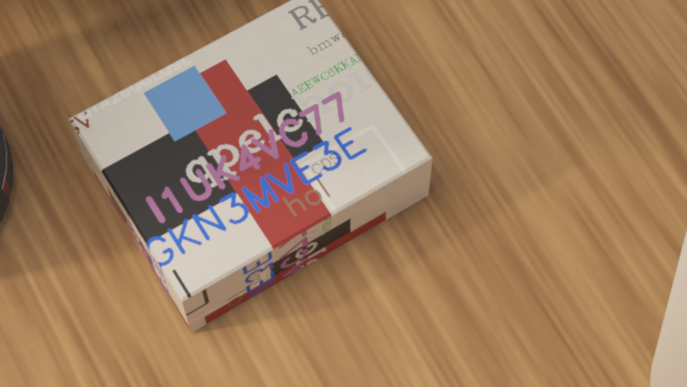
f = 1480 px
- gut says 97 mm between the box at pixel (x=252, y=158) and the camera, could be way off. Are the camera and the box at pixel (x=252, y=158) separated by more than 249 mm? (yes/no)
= yes
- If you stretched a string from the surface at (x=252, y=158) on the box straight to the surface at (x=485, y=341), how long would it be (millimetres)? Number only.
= 87
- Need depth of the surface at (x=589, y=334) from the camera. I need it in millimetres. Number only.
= 438
